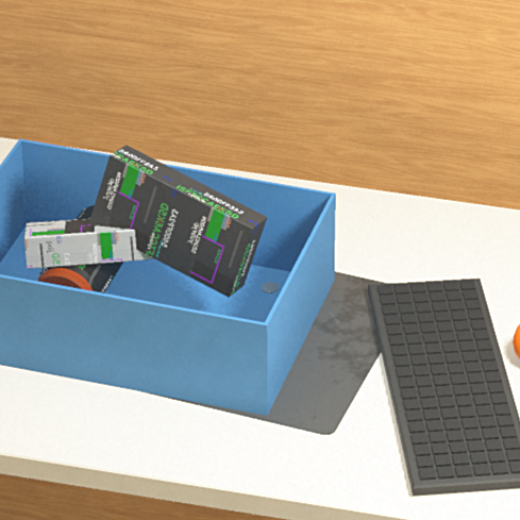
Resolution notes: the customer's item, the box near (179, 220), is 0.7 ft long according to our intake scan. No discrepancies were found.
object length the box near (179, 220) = 0.7 ft
